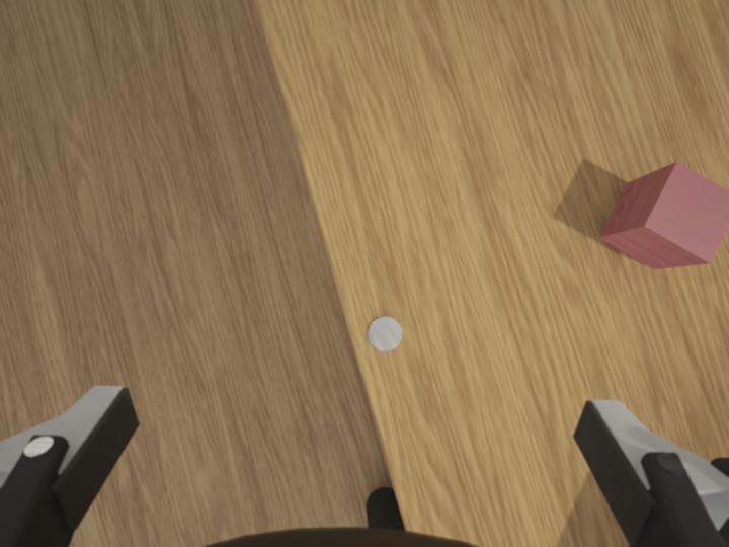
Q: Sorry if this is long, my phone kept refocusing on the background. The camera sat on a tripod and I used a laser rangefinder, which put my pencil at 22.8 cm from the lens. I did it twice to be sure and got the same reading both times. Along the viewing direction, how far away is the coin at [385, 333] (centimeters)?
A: 30 cm
